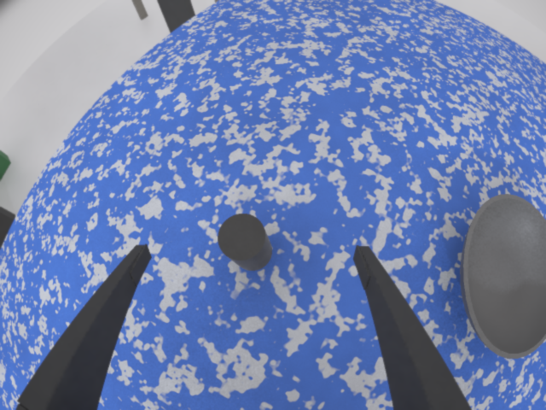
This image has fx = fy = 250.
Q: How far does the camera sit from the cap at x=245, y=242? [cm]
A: About 11.4 centimetres
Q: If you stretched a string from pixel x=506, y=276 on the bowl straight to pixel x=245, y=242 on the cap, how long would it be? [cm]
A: About 16.8 centimetres
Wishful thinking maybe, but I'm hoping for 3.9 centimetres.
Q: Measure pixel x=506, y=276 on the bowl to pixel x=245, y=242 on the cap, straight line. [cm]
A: About 16.8 centimetres
